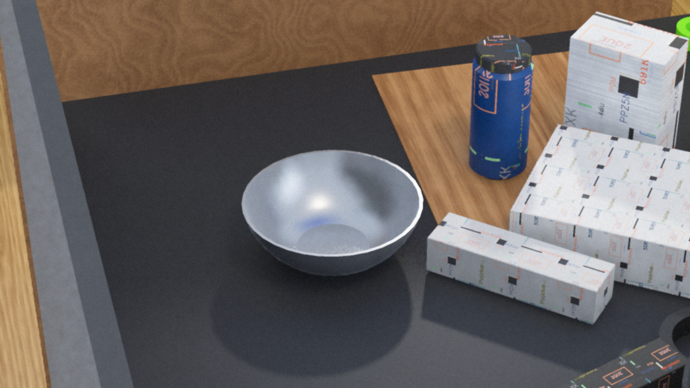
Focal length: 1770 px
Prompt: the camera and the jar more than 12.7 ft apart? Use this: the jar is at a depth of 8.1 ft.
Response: No

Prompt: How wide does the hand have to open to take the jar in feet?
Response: 0.3 ft

